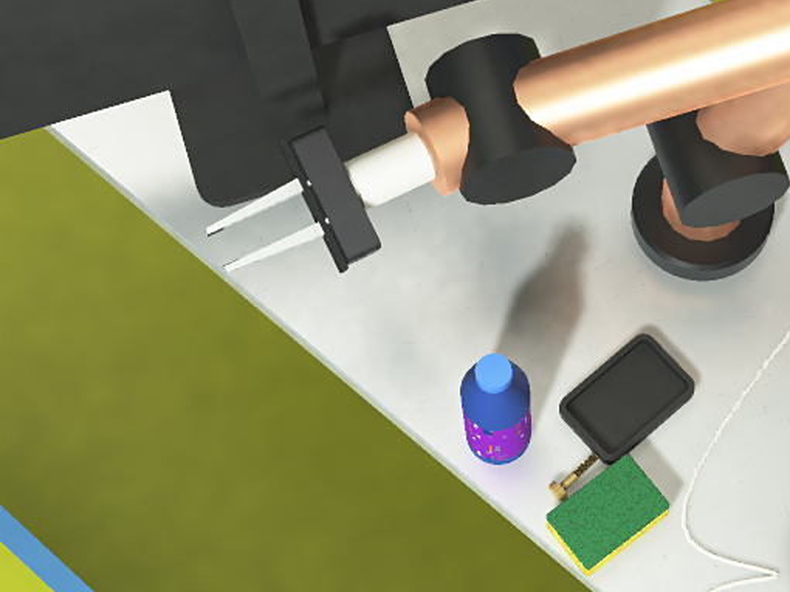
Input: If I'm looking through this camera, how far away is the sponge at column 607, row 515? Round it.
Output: 1.7 m
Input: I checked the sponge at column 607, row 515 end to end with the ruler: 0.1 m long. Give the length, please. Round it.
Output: 0.1 m
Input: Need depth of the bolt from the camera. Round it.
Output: 1.8 m
